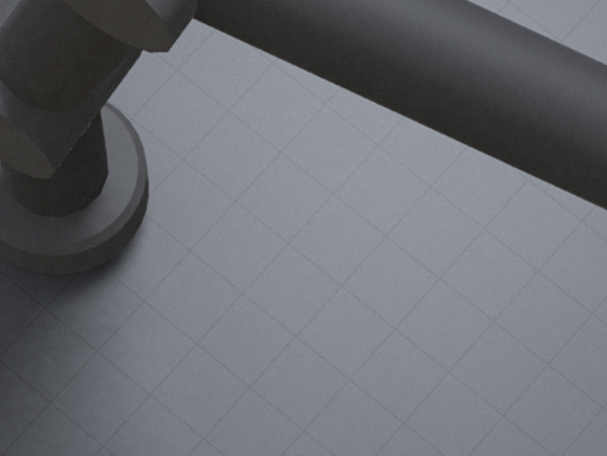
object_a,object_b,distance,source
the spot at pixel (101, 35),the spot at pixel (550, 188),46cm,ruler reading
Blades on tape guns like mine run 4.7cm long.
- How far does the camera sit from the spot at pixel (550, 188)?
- The z-distance from the camera to the spot at pixel (550, 188) is 219cm.
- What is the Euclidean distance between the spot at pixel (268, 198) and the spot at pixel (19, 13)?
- The spot at pixel (268, 198) and the spot at pixel (19, 13) are 32cm apart.
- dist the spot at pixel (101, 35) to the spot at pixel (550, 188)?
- The 3D distance between the spot at pixel (101, 35) and the spot at pixel (550, 188) comes to 46cm.
